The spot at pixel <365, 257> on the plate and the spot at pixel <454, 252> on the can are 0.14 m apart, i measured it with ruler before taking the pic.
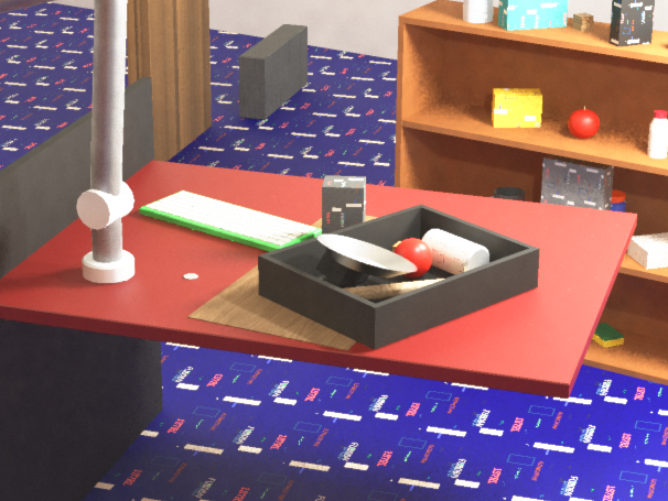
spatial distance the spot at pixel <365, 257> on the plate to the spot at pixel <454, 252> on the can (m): 0.14
